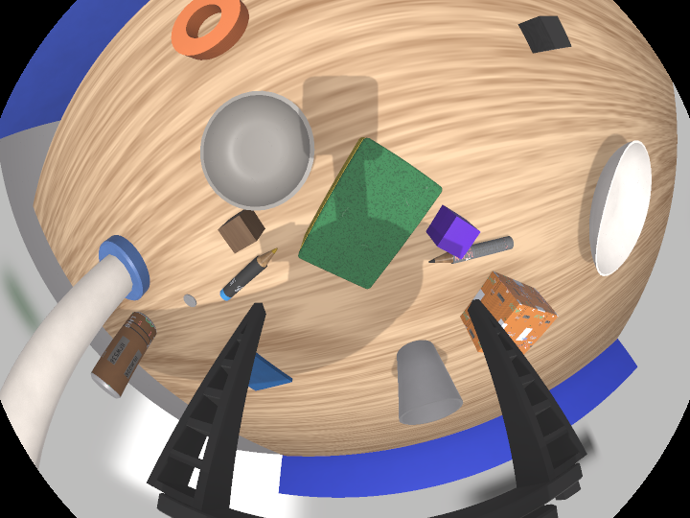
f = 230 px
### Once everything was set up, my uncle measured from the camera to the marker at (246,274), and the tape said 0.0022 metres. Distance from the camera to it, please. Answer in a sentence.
0.0022 metres can't be right. It looks like about 0.201 metres.

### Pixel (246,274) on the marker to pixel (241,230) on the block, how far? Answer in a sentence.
That's roughly 0.051 metres.

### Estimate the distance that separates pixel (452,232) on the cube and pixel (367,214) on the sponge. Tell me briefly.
Just about 0.071 metres.

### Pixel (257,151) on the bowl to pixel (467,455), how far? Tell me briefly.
0.907 metres

